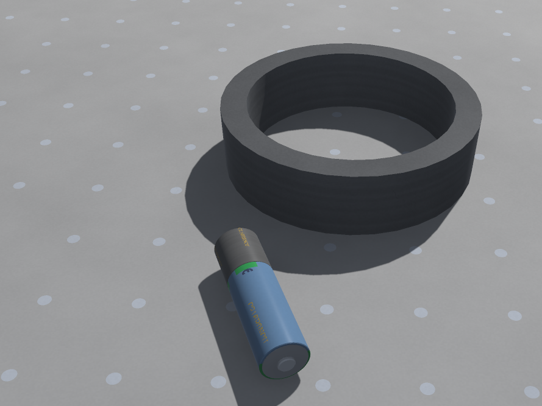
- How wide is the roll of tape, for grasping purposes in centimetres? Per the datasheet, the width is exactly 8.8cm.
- 8.8cm
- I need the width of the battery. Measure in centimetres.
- 1.4cm
